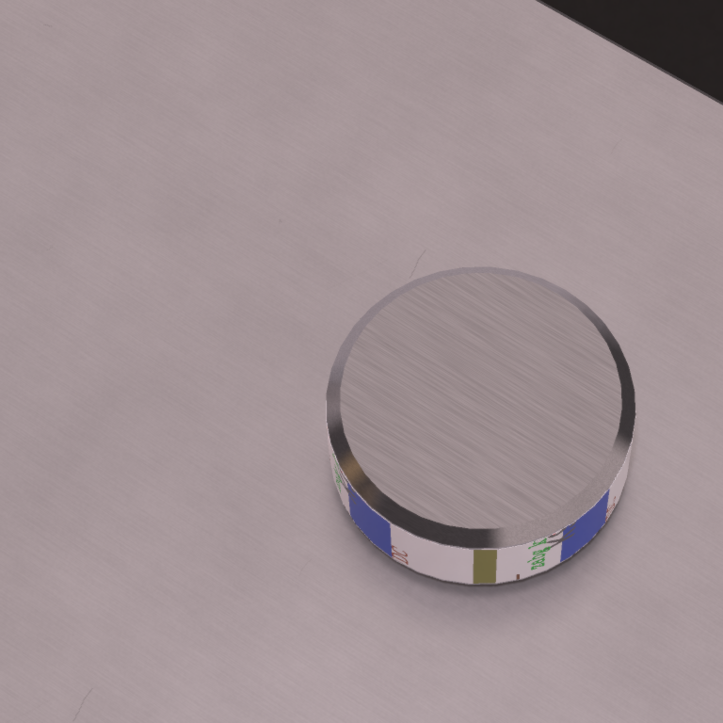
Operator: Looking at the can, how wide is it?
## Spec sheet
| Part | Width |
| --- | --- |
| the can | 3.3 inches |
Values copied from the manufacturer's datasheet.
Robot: The physical width of the can comes out to 3.3 inches.
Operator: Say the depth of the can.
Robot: In camera coordinates, the can has a depth of 29.1 inches.
